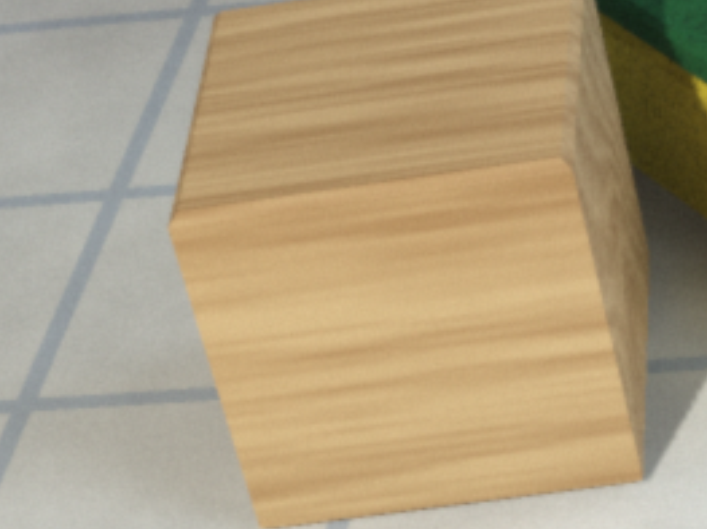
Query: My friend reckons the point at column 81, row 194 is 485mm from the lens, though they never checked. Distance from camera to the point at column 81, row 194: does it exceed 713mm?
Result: No
